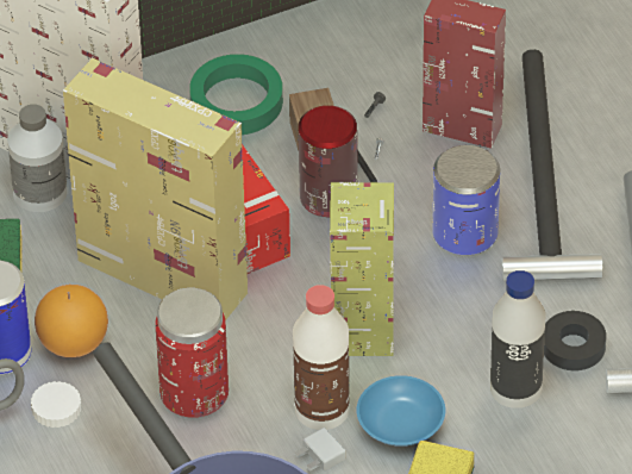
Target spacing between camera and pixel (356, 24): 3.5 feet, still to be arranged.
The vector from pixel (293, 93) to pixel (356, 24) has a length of 0.6 feet.
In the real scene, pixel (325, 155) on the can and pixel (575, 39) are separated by 1.4 feet, point to point.
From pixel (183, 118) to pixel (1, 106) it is 1.2 feet.
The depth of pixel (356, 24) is 14.9 feet.
